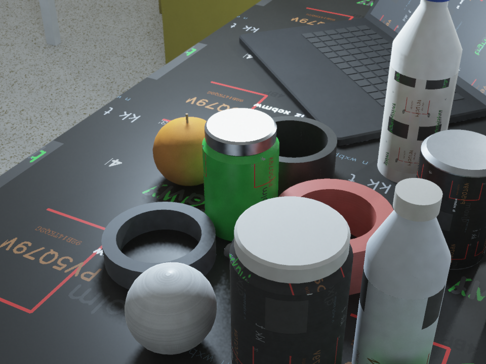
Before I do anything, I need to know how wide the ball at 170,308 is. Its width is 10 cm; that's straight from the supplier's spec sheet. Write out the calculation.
Actual size = 10.0 cm (as stated)
No estimate is needed, so the answer is 10.0 cm.
